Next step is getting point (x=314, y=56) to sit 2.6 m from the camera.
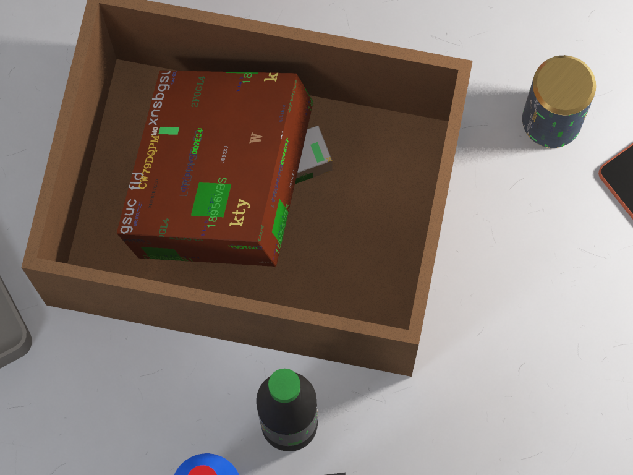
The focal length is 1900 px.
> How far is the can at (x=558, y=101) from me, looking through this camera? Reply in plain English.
Somewhere near 1.98 m.
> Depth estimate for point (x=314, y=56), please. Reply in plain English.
It's roughly 1.98 m from the lens.
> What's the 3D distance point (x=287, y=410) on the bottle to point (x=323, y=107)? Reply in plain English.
Just about 0.41 m.
